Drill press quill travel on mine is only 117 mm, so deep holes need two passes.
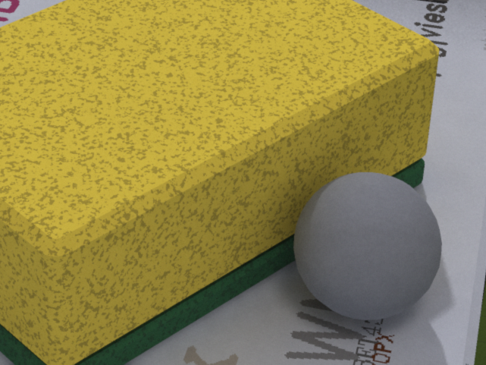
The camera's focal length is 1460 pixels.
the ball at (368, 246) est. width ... 26 mm
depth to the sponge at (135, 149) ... 254 mm
